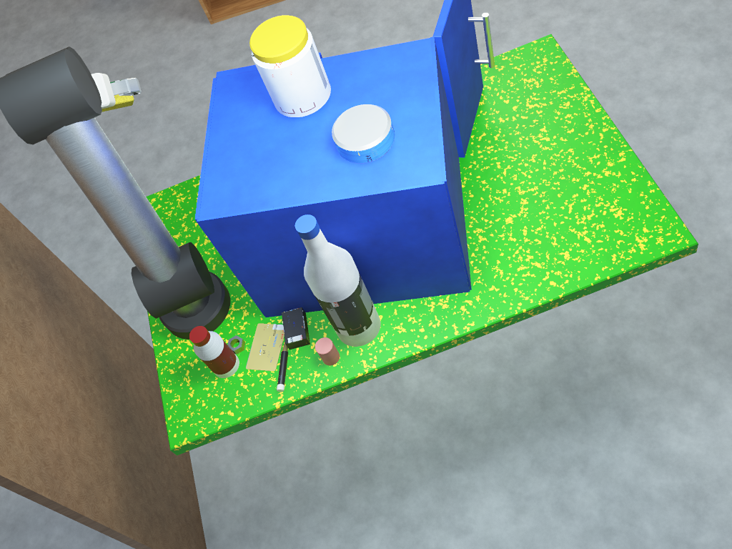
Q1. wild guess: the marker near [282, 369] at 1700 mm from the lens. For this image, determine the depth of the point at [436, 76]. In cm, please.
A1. 114.4

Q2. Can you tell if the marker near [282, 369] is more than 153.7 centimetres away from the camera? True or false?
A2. false

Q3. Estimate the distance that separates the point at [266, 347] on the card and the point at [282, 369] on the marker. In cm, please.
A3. 6.1

